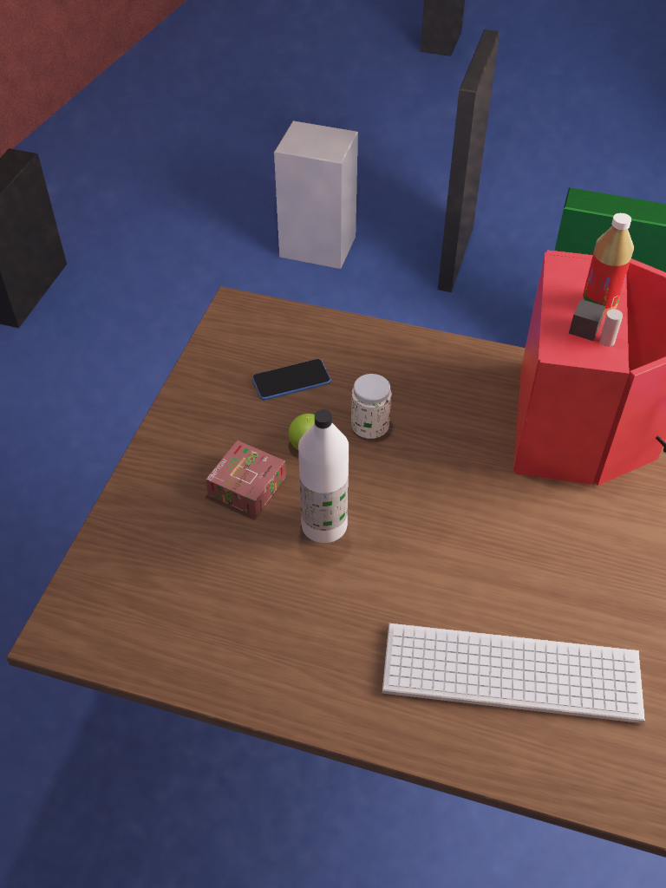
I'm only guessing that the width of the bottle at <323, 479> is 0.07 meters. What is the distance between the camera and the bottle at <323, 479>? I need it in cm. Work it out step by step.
Real size ≈ 8.6 cm
Edges: (299, 476), (348, 476)
Apparent size = 348 − 299 = 49 px
Focal length ≈ 970 px
Depth = focal length × real size / apparent size = 970 × 8.6 / 49 = 170.2 cm
